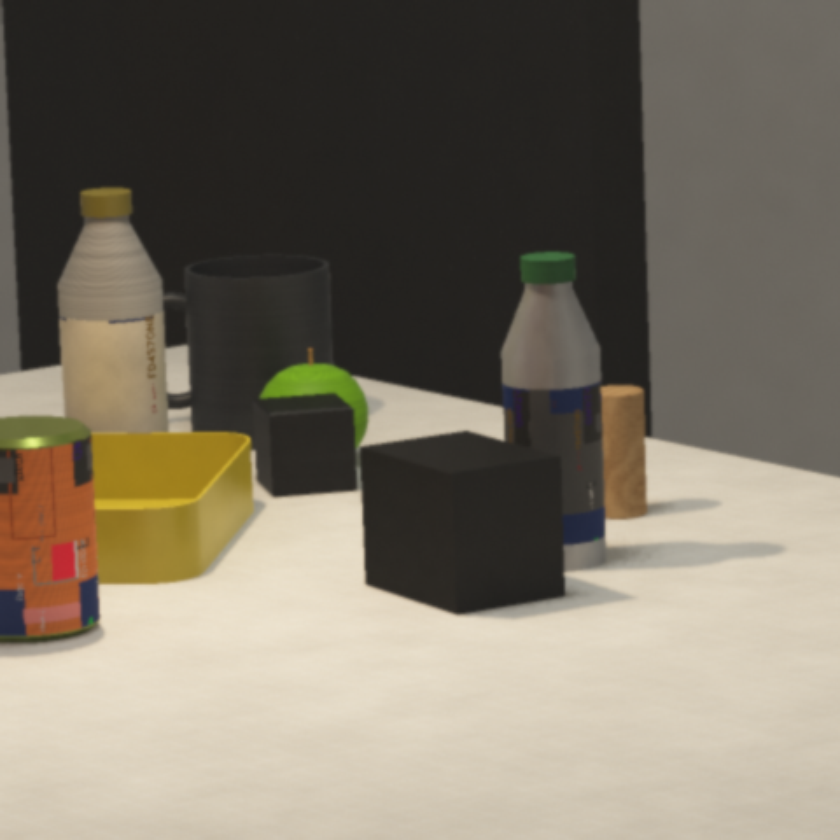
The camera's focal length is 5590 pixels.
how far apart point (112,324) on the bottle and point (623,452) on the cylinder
0.32m.
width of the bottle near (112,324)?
0.06m.
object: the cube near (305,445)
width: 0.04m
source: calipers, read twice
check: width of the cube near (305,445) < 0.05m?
Yes.
